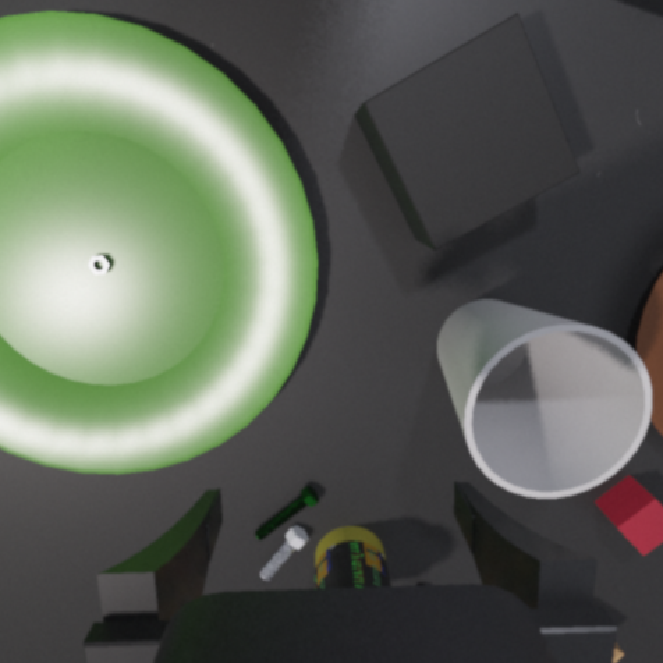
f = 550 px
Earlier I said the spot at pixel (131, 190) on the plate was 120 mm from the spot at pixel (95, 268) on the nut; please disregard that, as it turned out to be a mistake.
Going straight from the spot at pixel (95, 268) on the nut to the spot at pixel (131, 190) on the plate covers 48 mm.
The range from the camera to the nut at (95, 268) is 308 mm.
